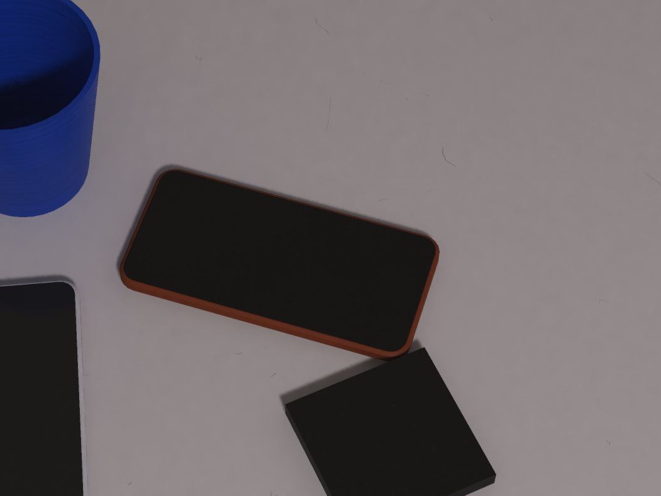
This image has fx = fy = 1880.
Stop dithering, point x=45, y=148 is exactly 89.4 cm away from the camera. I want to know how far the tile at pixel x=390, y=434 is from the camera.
about 88.5 cm
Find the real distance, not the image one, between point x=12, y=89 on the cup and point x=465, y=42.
about 24.6 cm
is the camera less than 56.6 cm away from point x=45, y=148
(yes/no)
no
